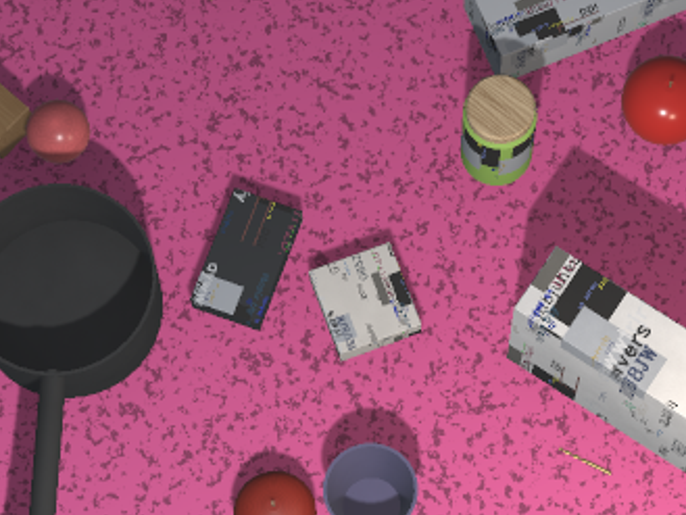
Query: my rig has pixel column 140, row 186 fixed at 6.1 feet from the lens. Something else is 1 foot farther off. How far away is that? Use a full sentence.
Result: Going by the figure you gave, it's 7.1 feet.
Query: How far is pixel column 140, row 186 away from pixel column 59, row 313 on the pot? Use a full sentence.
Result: Between pixel column 59, row 313 on the pot and pixel column 140, row 186, the distance is 0.3 feet.
